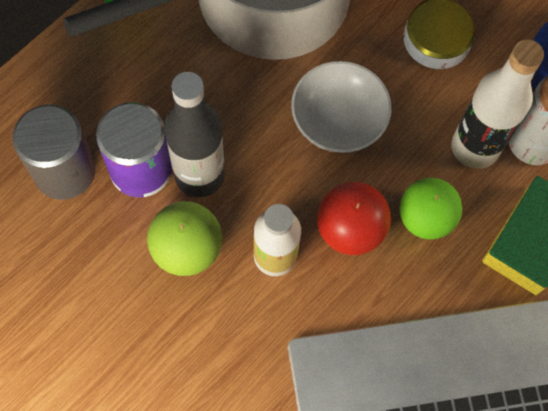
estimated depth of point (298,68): 118 centimetres
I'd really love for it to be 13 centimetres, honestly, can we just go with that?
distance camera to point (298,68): 118 centimetres
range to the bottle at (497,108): 100 centimetres
